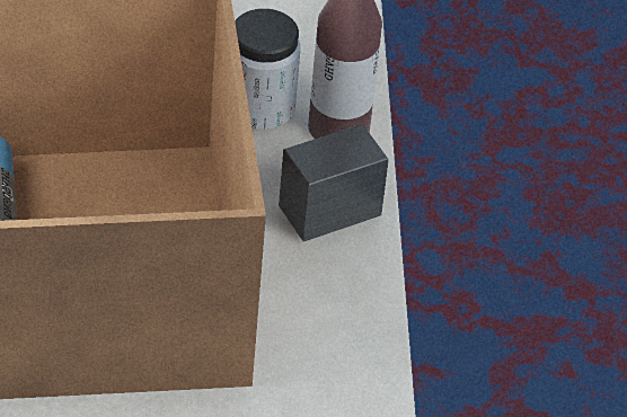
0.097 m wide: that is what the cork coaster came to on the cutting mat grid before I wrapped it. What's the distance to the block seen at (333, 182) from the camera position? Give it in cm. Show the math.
Physical span ≈ 10.8 cm
Edges: (278, 200), (387, 164)
Span in pixels = √((387 - 278)² + (200 - 164)²) = 115 px
Focal length ≈ 2610 px
Depth = focal length · physical span / span in pixels = 2610 · 10.8 / 115 = 245.1 cm
